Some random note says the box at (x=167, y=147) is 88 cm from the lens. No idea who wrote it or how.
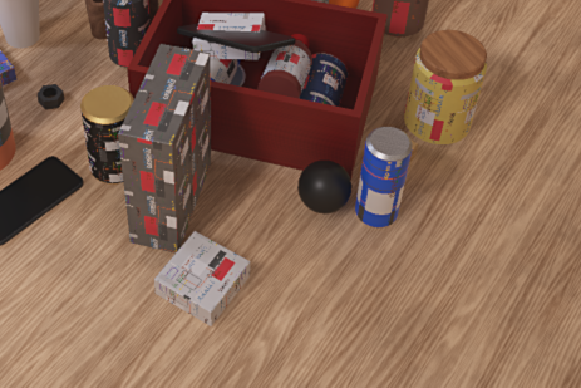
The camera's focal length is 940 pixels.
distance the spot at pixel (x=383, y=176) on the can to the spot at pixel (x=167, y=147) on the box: 26 cm
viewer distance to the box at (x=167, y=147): 100 cm
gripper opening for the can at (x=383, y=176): 5 cm
